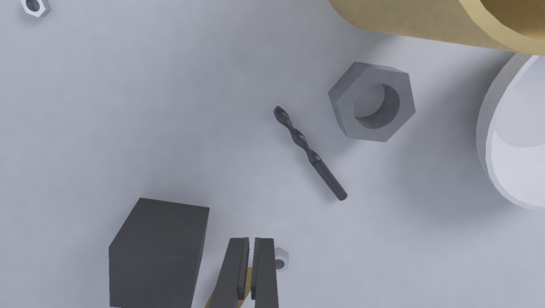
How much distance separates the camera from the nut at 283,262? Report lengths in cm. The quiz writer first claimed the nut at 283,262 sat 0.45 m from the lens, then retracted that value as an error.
Approximately 22.1 centimeters
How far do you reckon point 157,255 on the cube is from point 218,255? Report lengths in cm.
Approximately 7 centimeters
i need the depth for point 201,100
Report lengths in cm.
Approximately 17 centimeters
